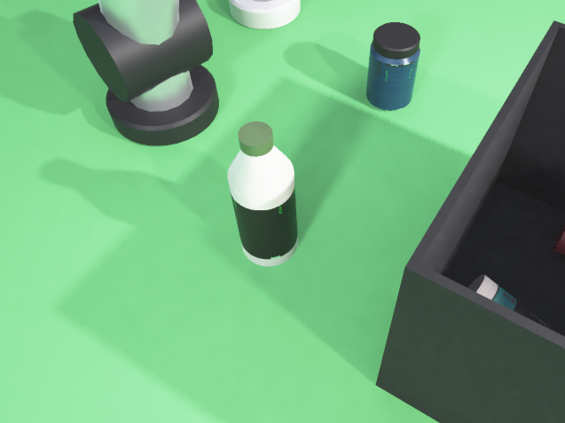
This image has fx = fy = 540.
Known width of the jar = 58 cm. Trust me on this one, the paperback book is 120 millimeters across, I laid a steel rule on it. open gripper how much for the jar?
I think there's been a mix-up: it looks like 58 millimeters, not 58 cm.
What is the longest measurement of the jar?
That's around 110 millimeters.
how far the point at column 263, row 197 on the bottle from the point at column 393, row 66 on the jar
Straight line: 277 millimeters.
